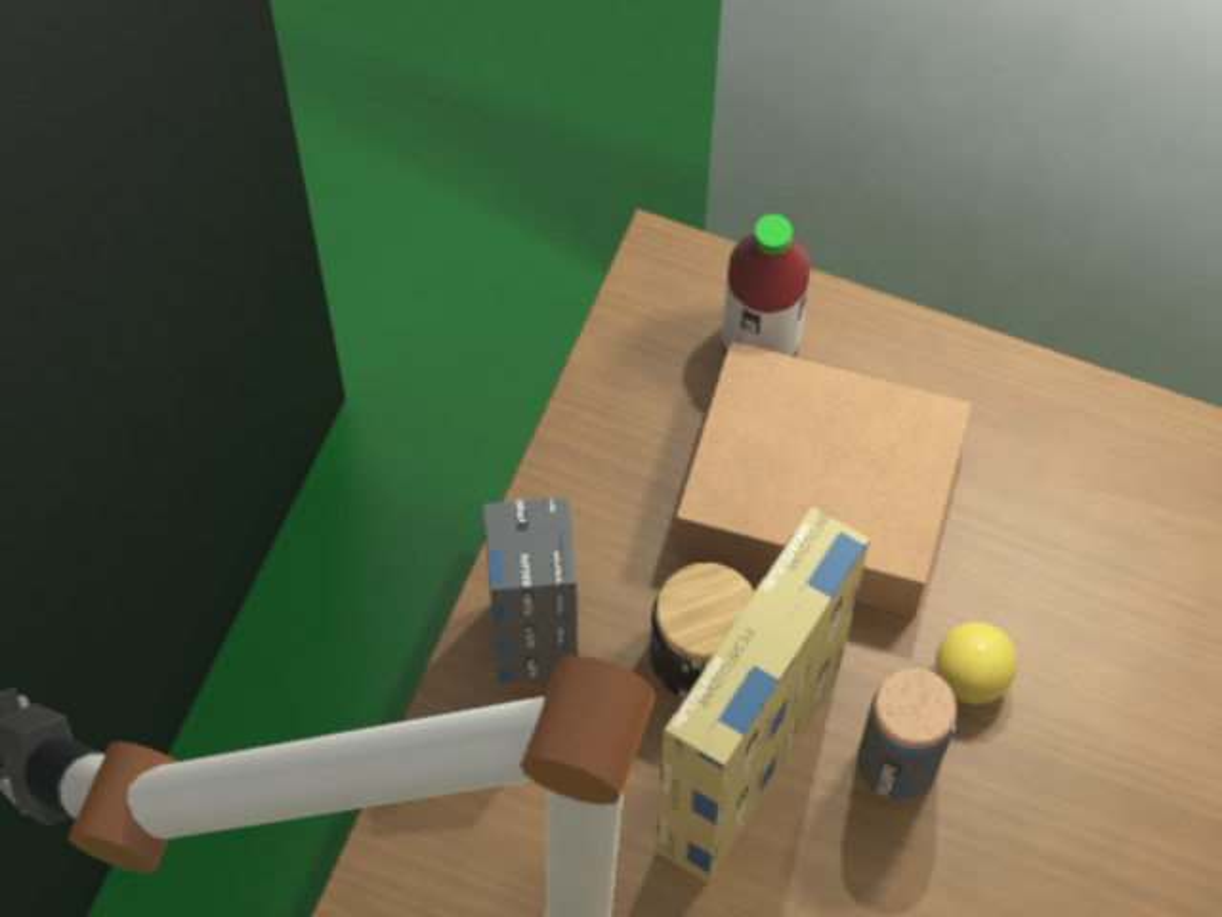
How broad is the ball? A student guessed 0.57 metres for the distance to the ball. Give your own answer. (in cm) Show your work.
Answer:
Distance ≈ 207.3 cm
Opposite edges: (947, 684), (1007, 639)
Apparent size = √((1007 − 947)² + (684 − 639)²) = 75 px
Focal length ≈ 2550 px
True size = distance × apparent size ÷ focal length = 207.3 × 75 ÷ 2550 = 6.1 cm
